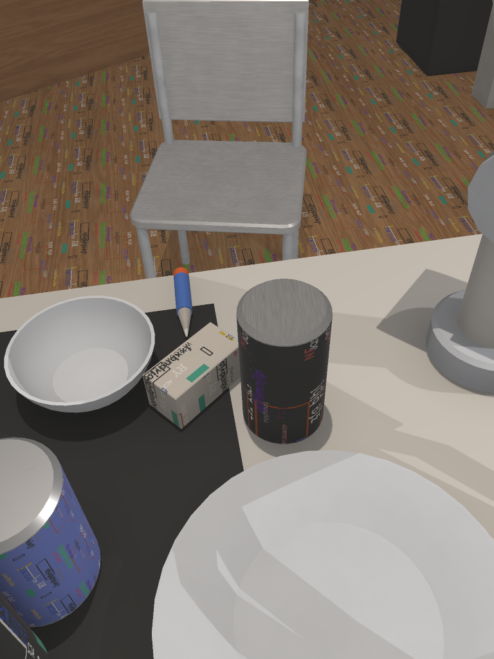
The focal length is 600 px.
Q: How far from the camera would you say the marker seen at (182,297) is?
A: 573 mm
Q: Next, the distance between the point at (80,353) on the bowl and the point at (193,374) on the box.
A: 129 mm
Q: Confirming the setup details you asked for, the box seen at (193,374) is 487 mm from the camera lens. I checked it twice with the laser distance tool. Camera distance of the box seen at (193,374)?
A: 487 mm
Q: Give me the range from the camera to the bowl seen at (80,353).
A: 558 mm
